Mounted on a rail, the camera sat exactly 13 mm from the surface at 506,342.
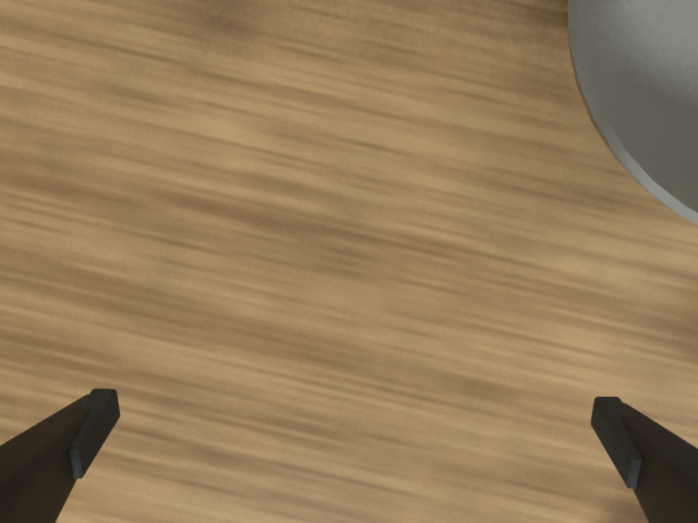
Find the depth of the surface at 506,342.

13 mm can't be right. It looks like about 218 mm.

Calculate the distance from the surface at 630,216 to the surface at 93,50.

198 mm

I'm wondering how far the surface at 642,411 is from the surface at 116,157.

205 mm

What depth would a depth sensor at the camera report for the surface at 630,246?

219 mm

